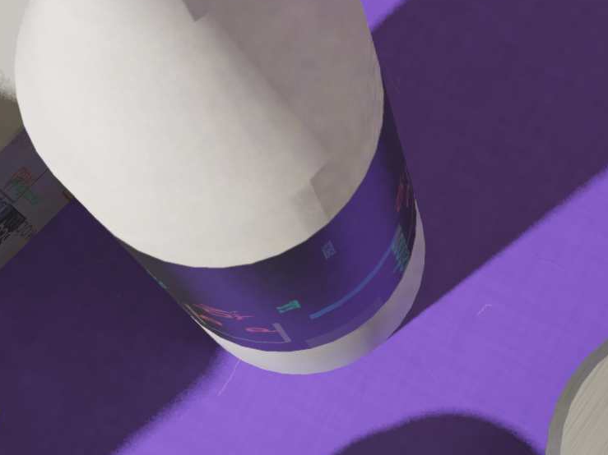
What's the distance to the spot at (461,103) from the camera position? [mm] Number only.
570
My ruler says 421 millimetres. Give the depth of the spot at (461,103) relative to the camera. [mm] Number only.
421
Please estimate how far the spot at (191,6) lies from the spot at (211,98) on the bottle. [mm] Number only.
19
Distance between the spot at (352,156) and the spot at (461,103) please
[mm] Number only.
135
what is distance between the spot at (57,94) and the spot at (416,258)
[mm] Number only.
145
